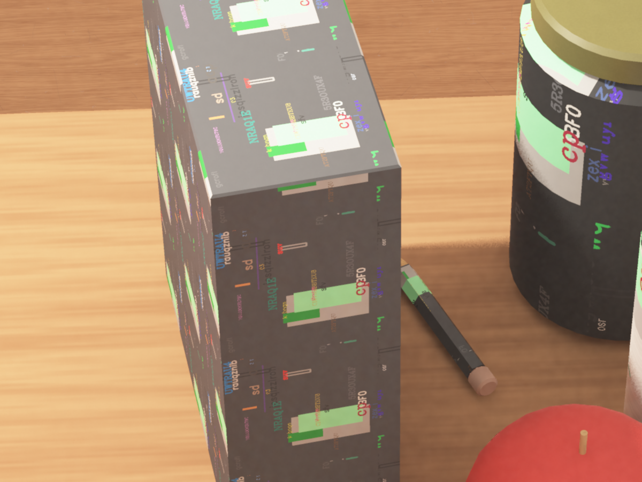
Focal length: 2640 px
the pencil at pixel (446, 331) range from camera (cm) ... 103.7
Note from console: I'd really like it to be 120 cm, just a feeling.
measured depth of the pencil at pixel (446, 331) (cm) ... 103.7
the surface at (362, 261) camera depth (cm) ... 87
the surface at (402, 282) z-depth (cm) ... 105.9
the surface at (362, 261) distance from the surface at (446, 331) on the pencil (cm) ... 17.3
